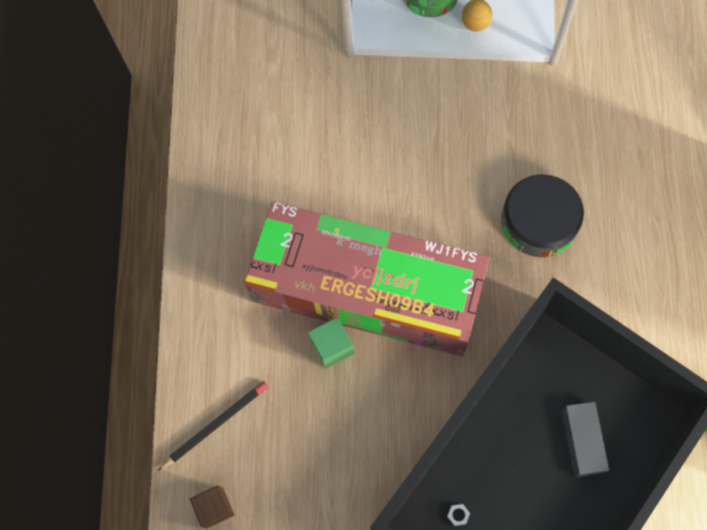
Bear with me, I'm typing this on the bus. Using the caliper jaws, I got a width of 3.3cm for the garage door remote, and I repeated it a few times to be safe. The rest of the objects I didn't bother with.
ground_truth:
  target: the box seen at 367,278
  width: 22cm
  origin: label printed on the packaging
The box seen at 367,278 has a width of 22cm.
